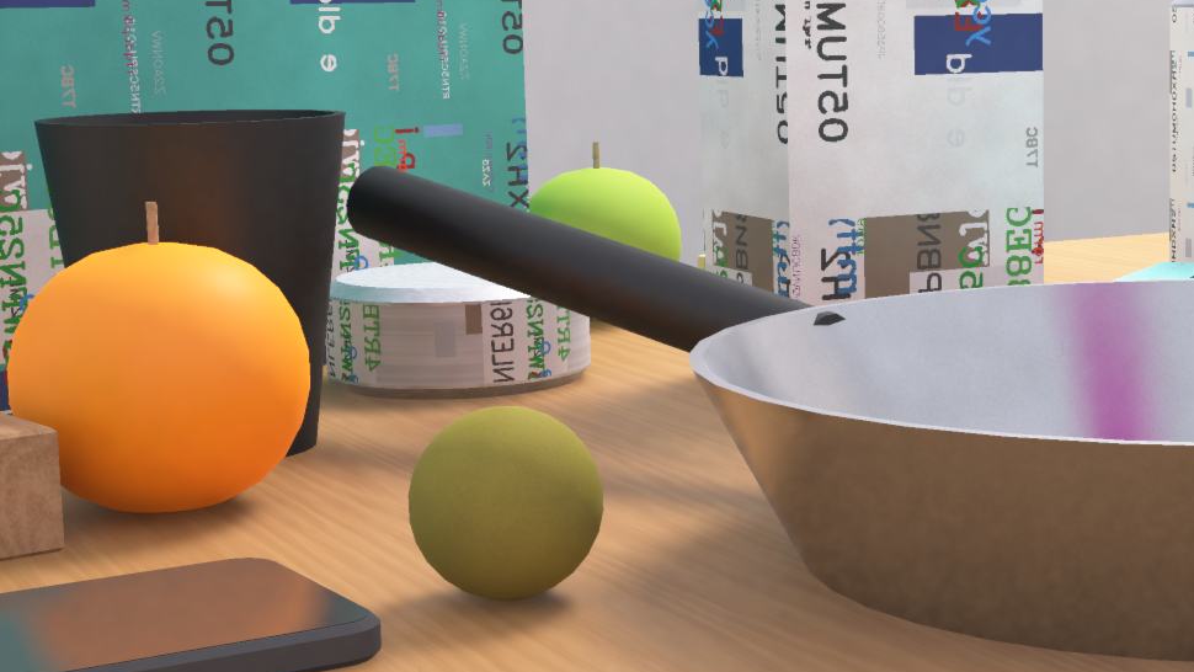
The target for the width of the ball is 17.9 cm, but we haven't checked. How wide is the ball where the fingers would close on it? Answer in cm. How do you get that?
Depth: about 47.3 cm
Edges: (409, 503), (602, 503)
Size in the image = 602 - 409 = 193 px
Focal length: about 2350 px
True size = depth * size in the image / focal length = 47.3 * 193 / 2350 = 3.9 cm
